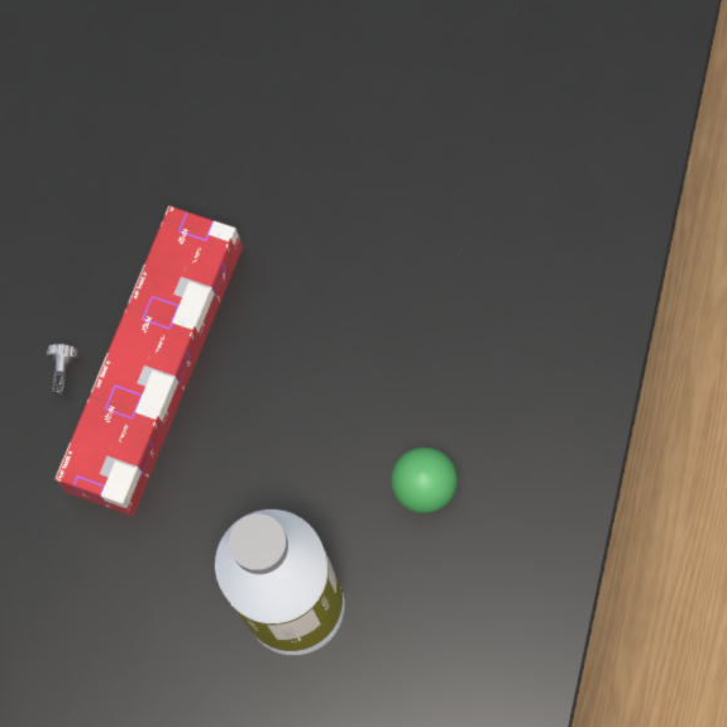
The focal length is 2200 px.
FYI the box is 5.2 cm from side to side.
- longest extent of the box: 19.1 cm
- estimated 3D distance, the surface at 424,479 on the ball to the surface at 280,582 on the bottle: 16.2 cm
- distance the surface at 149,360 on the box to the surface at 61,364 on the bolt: 6.5 cm
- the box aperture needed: 5.2 cm
